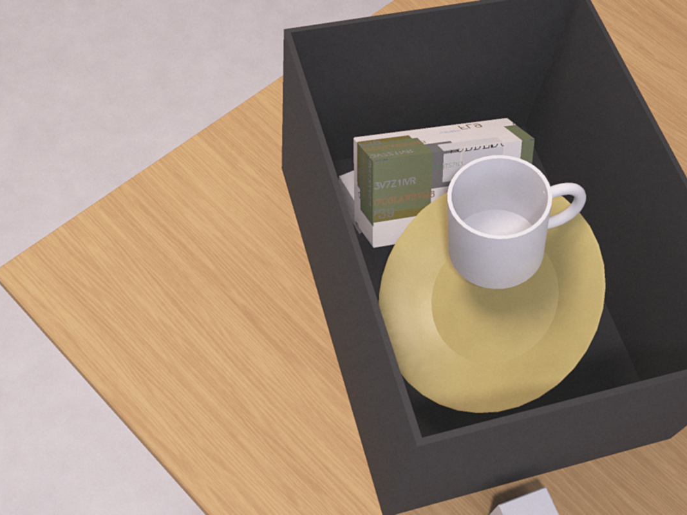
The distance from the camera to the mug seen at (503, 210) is 817 millimetres.
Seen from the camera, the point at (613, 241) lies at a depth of 890 millimetres.
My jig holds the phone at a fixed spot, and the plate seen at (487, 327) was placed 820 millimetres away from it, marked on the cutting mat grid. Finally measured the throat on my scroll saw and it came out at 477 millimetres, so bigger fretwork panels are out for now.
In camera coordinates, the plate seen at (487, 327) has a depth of 820 millimetres.
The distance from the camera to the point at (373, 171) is 833 millimetres.
